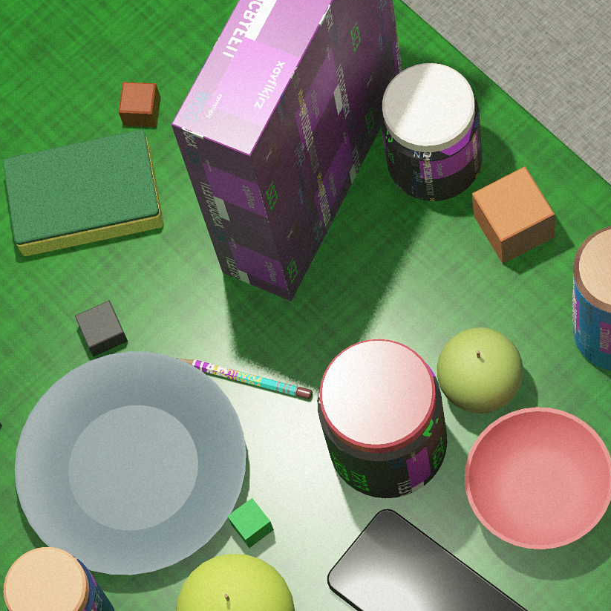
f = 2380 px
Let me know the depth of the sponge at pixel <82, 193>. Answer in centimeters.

180 cm

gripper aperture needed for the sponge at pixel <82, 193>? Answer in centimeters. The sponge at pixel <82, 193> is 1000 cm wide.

About 8 cm, going by the photo. Is 1000 cm a typo?

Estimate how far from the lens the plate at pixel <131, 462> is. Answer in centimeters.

174 cm

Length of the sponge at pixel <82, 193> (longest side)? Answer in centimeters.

11 cm

